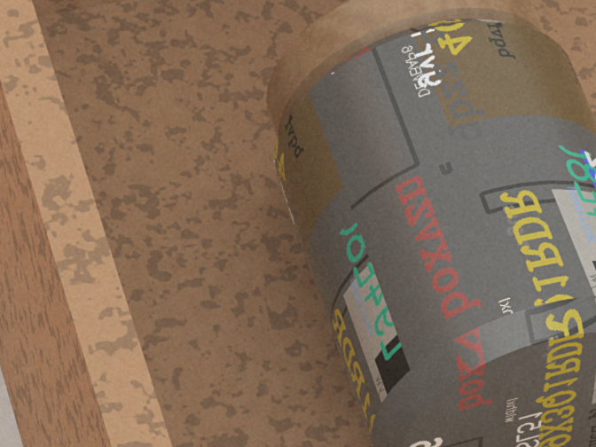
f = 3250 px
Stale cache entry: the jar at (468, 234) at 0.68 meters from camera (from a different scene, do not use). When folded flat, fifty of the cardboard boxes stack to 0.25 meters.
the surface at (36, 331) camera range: 0.74 meters
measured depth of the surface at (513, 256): 0.75 meters
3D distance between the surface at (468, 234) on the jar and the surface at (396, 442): 0.05 meters
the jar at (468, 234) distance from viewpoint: 0.75 meters
